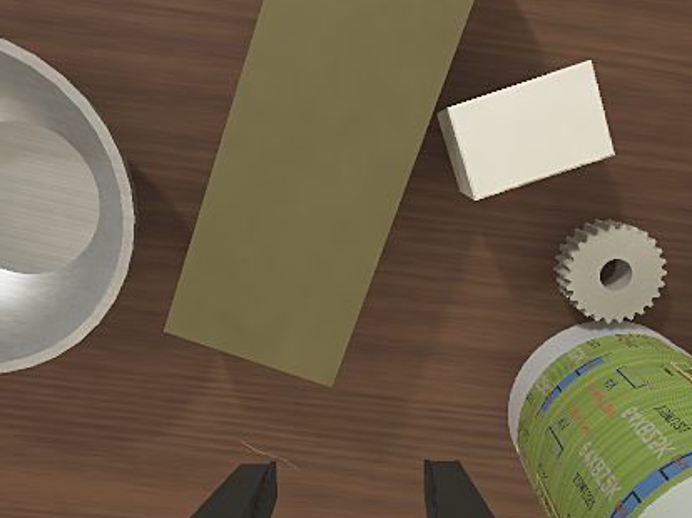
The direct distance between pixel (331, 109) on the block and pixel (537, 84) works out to 5.5 centimeters.
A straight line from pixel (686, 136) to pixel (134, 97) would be 17.7 centimeters long.
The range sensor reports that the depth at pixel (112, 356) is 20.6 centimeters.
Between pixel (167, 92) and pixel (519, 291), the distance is 13.1 centimeters.
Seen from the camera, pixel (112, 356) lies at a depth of 20.6 centimeters.
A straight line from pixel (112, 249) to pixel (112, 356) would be 4.3 centimeters long.
